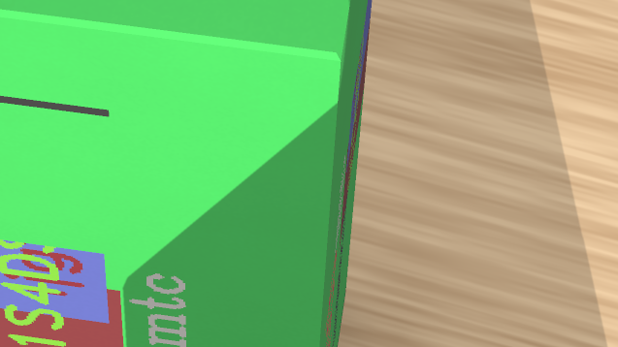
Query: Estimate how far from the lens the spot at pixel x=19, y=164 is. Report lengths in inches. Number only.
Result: 15.7
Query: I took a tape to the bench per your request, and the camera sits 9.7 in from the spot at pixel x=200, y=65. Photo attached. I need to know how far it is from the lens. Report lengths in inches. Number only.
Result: 9.7
